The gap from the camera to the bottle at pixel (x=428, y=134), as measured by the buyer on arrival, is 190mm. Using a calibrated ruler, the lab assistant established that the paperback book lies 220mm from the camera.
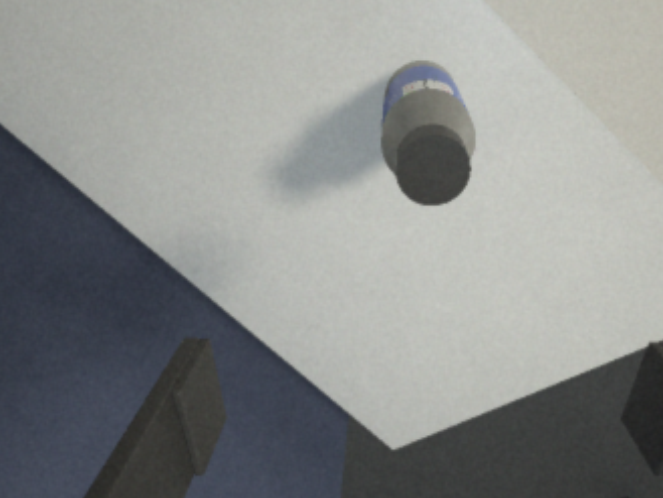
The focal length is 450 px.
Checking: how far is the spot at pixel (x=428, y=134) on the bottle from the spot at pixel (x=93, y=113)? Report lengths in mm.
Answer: About 242mm
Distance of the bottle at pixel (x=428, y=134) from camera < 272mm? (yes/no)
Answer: Yes
